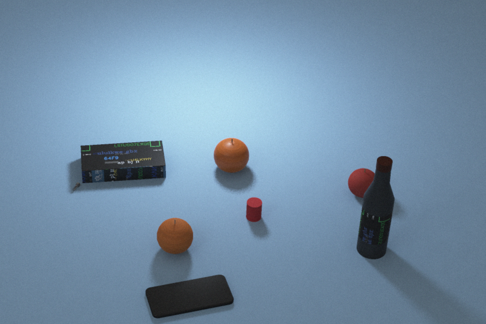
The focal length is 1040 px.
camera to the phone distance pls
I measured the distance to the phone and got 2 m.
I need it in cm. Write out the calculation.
Distance from the camera = 200.0 cm (given)
Answer: 200.0 cm
